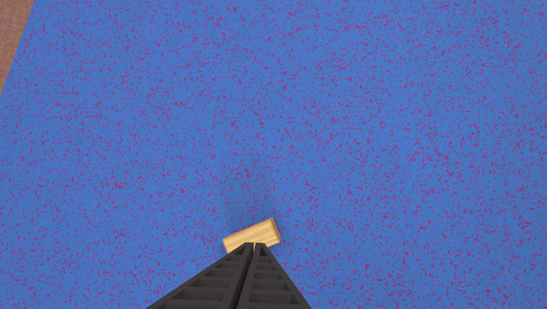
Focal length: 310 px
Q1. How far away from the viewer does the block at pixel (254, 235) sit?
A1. 269 millimeters

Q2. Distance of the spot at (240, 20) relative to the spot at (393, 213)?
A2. 247 millimeters

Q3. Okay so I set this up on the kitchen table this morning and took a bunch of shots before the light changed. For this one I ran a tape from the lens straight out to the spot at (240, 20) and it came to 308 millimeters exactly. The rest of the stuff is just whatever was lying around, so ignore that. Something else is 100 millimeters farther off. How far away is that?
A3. 408 millimeters

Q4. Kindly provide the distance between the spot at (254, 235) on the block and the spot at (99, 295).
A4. 160 millimeters

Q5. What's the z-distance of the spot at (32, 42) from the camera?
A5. 322 millimeters

